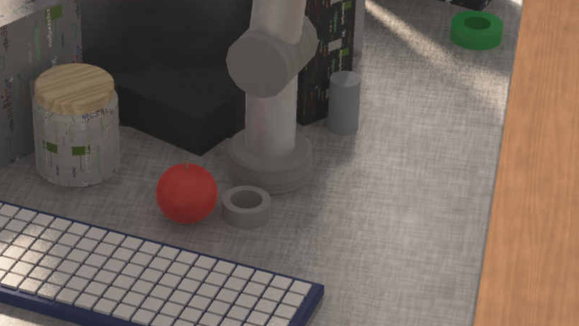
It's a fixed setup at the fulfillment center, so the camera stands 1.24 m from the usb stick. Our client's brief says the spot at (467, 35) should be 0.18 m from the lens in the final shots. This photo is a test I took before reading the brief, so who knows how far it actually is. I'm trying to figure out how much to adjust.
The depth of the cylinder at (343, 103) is 1.76 m.
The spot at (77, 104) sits 1.62 m from the camera.
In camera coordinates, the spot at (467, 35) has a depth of 1.93 m.
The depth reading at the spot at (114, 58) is 1.86 m.
